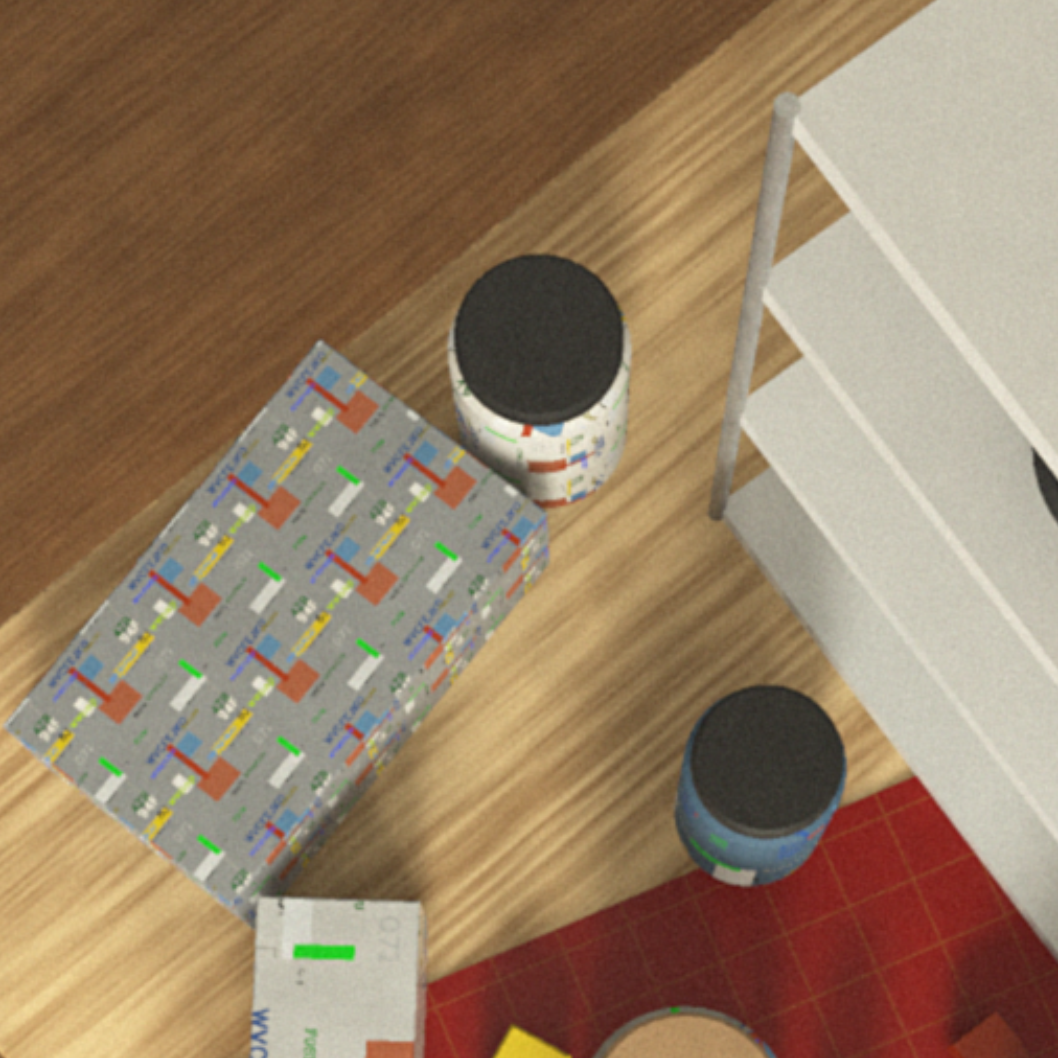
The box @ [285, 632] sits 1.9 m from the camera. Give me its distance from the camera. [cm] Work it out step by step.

Depth ≈ 190.0 cm (given)
So the depth is 190.0 cm.
